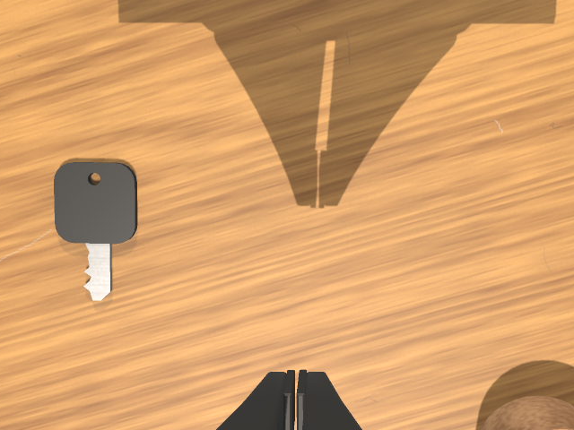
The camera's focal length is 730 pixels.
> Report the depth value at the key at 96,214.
0.235 m
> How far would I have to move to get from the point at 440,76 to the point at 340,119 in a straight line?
0.034 m
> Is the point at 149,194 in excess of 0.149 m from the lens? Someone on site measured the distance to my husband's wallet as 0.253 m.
yes
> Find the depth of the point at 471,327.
0.233 m
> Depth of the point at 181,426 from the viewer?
0.244 m
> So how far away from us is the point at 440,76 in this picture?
0.225 m
